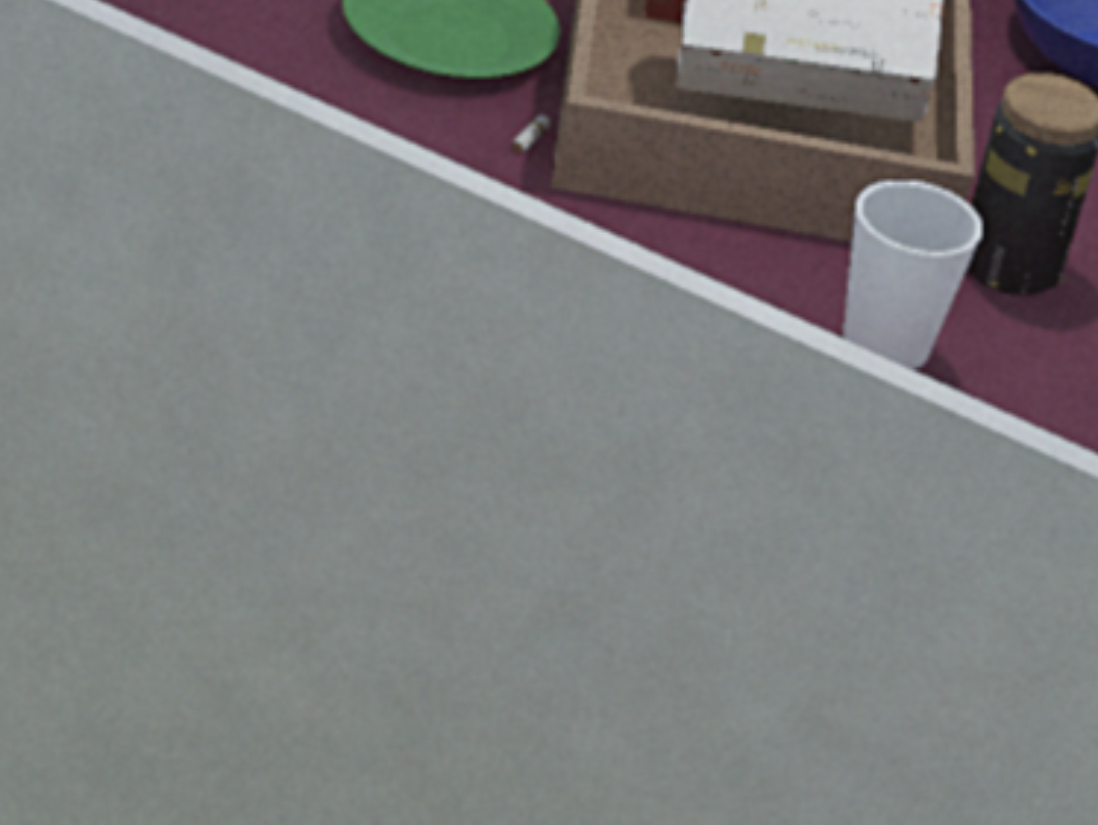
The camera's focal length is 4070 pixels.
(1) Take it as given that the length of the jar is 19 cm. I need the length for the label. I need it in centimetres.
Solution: 19 cm
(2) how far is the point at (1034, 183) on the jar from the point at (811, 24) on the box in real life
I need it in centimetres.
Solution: 26 cm
